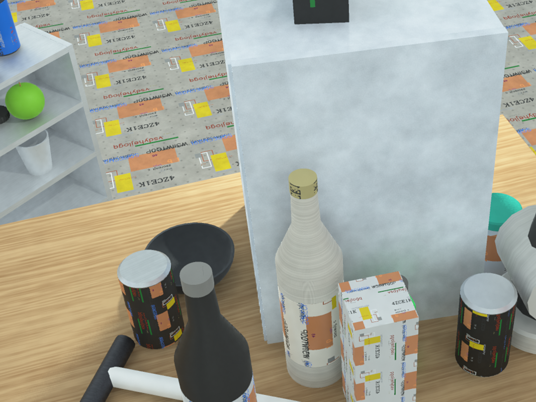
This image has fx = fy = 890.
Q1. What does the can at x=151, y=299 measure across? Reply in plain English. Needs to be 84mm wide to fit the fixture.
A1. I'd put it at 64mm.

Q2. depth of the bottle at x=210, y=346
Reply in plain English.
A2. About 855mm from the camera.

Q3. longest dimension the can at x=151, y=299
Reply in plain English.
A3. That's around 133mm.

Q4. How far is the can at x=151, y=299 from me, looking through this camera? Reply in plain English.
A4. Maybe 1080mm.

